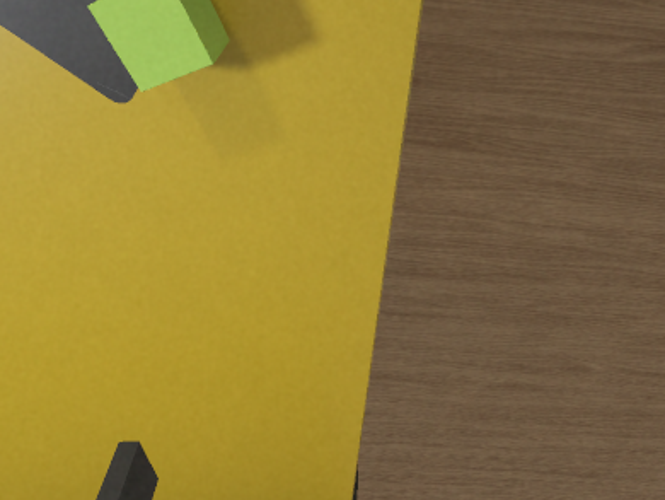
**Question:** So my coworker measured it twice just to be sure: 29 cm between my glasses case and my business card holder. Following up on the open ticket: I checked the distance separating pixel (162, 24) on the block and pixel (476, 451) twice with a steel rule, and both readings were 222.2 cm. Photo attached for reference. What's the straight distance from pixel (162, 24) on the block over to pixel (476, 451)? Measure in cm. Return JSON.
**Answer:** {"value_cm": 222.2}

